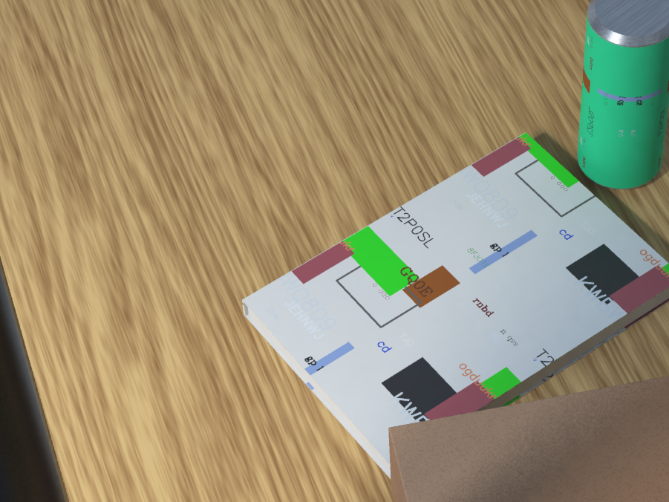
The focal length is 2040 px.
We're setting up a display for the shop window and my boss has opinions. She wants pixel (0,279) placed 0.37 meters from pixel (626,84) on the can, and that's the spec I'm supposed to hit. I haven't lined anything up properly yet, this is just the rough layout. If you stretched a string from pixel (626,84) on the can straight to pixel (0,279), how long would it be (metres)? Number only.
0.587
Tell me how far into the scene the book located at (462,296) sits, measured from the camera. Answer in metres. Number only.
1.205
